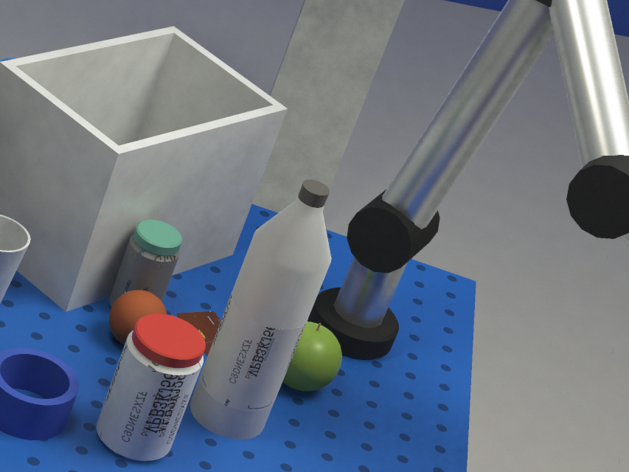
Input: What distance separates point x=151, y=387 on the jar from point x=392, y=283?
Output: They're about 1.4 feet apart.
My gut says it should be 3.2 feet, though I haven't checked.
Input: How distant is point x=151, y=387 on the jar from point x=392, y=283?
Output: 1.4 feet
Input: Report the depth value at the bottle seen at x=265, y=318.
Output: 7.4 feet from the camera.
